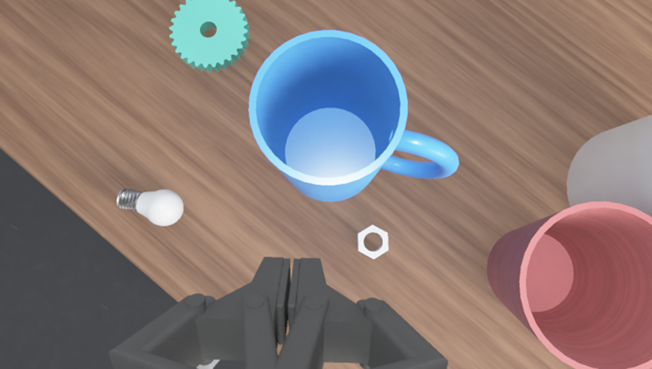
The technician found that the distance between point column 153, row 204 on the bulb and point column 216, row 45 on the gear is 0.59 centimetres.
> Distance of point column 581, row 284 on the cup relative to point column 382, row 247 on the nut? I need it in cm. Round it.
13 centimetres
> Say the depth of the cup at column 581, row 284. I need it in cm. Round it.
27 centimetres
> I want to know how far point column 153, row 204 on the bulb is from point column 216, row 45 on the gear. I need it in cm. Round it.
Roughly 12 centimetres. The 0.59 centimetres figure must have the wrong number or unit.
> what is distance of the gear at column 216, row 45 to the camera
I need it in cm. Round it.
29 centimetres
